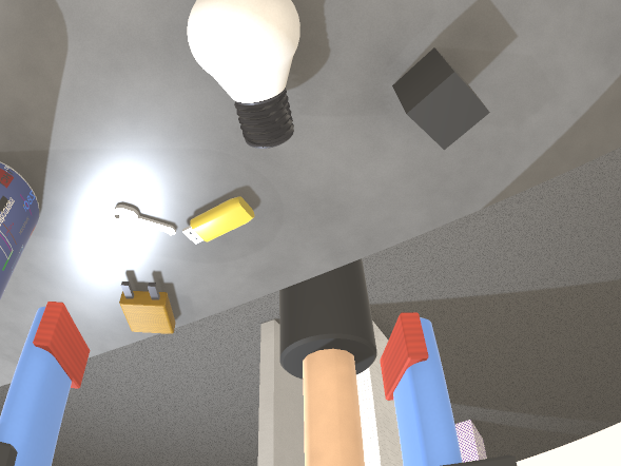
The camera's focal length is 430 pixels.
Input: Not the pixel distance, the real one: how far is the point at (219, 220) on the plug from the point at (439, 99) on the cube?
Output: About 15.2 centimeters.
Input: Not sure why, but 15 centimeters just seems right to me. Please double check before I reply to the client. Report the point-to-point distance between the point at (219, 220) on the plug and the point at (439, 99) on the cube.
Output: About 15.2 centimeters.
